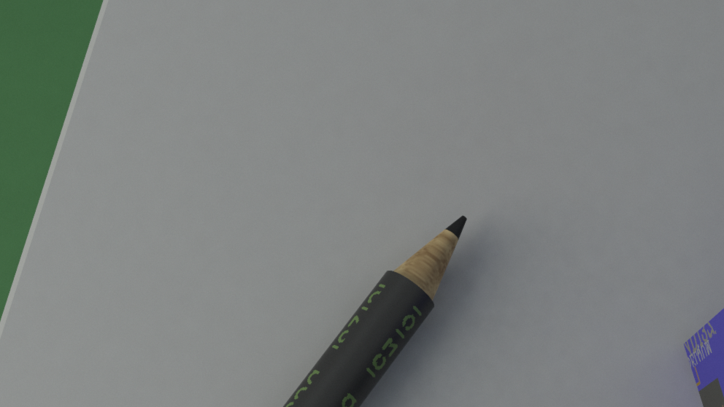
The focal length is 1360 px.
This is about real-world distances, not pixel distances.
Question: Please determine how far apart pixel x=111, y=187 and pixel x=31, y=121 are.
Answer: It's about 88.6 centimetres.

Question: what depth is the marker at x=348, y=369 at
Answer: Around 34.4 centimetres.

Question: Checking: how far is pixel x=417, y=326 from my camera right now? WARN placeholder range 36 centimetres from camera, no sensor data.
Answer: Approximately 35.3 centimetres.

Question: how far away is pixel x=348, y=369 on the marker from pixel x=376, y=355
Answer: Roughly 0.8 centimetres in a straight line.

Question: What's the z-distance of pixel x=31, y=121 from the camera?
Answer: Around 122.7 centimetres.

